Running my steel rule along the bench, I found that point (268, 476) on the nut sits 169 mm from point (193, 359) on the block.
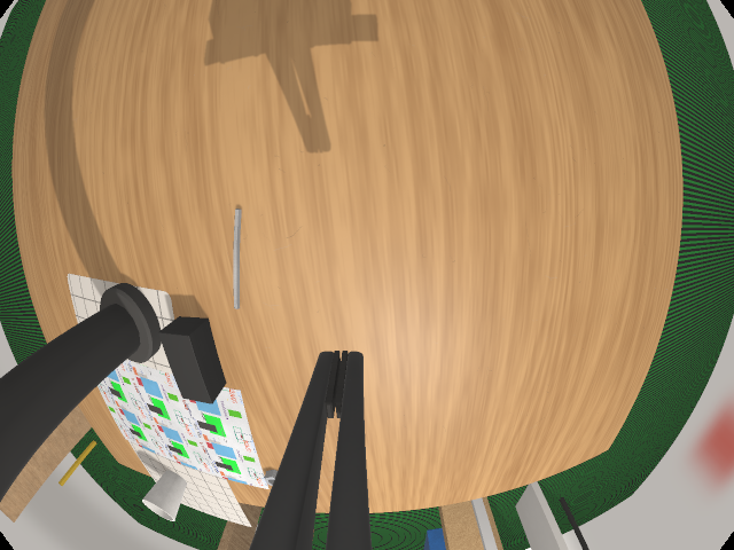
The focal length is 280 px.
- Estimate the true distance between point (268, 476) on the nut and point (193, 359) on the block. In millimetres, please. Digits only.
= 169
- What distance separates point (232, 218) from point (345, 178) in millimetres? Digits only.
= 78
